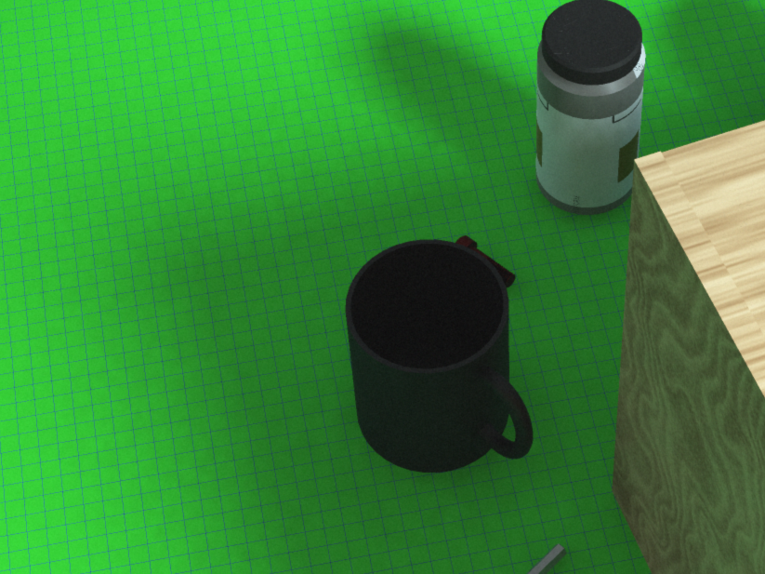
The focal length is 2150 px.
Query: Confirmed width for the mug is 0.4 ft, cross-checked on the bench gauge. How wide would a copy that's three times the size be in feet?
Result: 1.2
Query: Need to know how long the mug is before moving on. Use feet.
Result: 0.6
